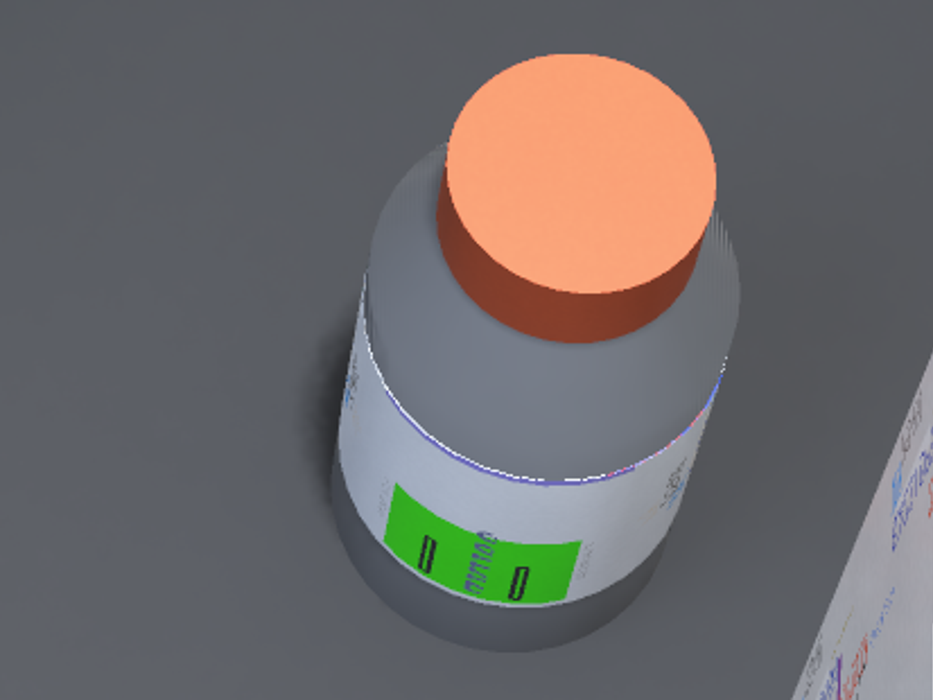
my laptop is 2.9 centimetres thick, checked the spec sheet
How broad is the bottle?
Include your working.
Distance from the camera ≈ 59.9 cm
Edge pixels: (361, 299), (710, 404)
Apparent size = √((710 - 361)² + (404 - 299)²) = 364 px
Focal length ≈ 5190 px
True size = distance from the camera × apparent size / focal length = 59.9 × 364 / 5190 = 4.2 cm
